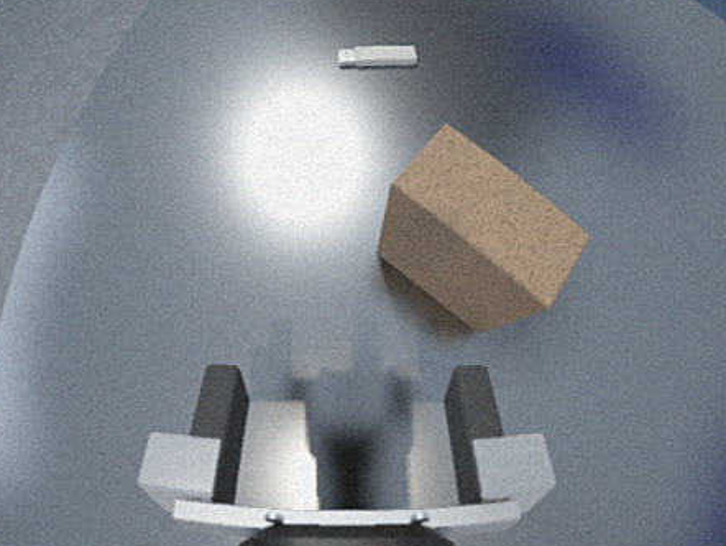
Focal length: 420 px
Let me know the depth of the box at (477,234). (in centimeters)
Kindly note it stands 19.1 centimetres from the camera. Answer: 19.1 centimeters
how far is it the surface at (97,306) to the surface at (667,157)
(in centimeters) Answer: approx. 55.5 centimeters
